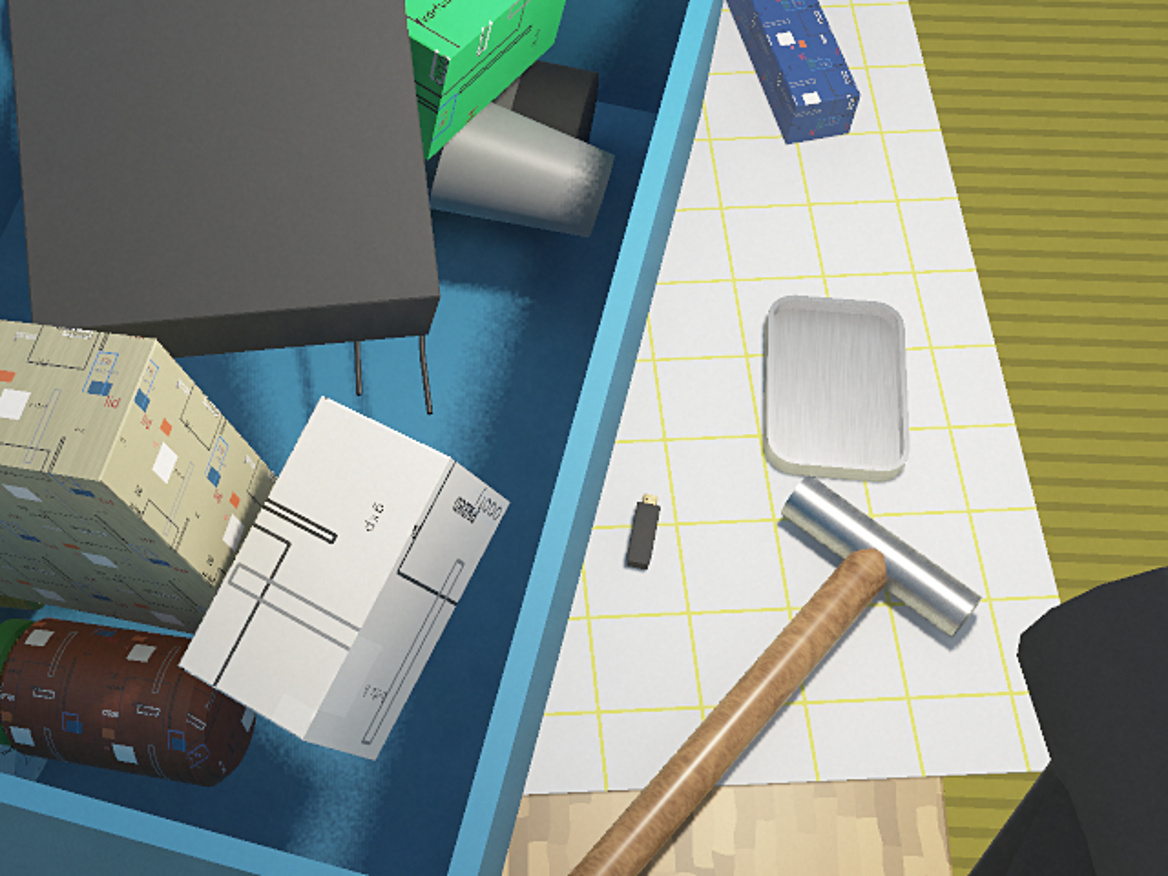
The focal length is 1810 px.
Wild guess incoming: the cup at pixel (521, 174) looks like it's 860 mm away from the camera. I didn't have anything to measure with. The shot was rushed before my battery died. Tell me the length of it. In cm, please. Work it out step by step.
Distance ≈ 98.0 cm
Opposite edges: (444, 150), (602, 195)
Span in the image = √((602 − 444)² + (195 − 150)²) = 164 px
Physical span = distance × span in the image ÷ focal length = 98.0 × 164 ÷ 1810 = 8.9 cm
